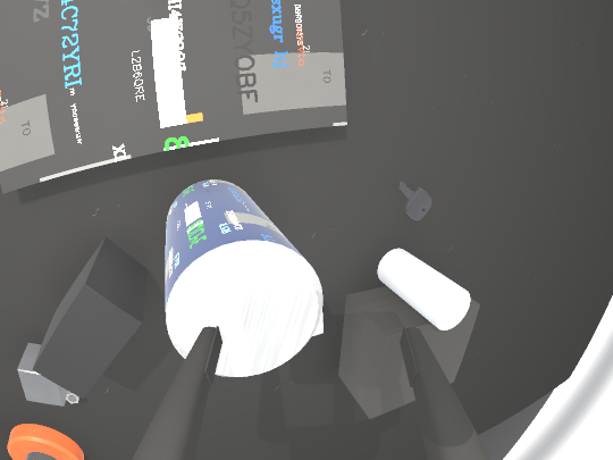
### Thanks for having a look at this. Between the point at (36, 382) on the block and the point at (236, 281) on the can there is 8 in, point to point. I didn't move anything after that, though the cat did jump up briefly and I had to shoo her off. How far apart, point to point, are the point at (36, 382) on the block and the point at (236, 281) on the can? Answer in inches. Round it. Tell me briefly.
Based on your figure, 8 in.

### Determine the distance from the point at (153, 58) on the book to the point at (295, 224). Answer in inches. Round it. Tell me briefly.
6 in

